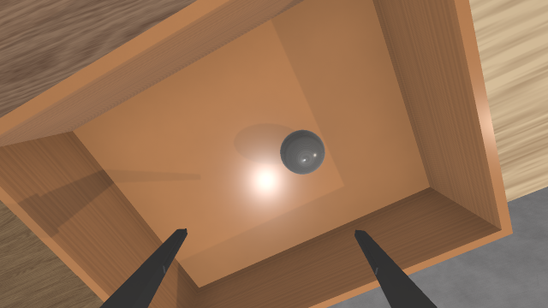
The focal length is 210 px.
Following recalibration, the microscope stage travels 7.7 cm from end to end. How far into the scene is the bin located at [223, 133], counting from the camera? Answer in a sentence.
The bin located at [223, 133] has a depth from the camera of 20.4 cm.

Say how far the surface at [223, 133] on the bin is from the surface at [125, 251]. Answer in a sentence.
The surface at [223, 133] on the bin and the surface at [125, 251] are 13.8 cm apart.

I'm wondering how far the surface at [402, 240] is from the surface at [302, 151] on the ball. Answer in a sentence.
The Euclidean distance from the surface at [302, 151] on the ball to the surface at [402, 240] measures 12.1 cm.

